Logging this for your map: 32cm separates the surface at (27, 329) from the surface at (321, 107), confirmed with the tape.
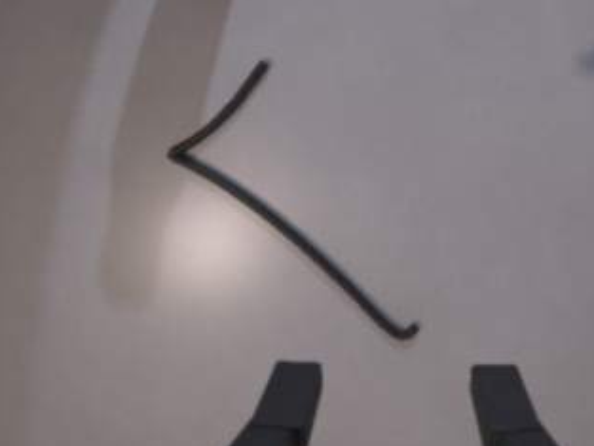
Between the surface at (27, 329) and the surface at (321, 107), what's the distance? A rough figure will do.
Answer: 32cm
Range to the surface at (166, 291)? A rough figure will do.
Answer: 47cm
